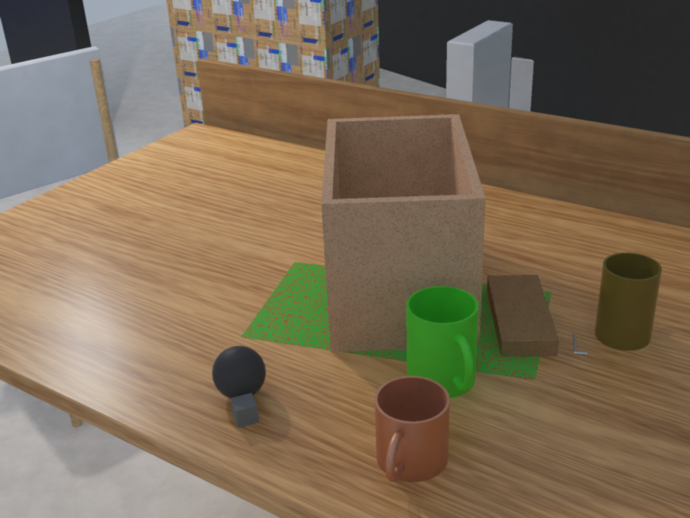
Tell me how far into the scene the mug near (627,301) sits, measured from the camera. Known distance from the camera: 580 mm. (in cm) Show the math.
Depth: about 58.0 cm (given)
Answer: 58.0 cm
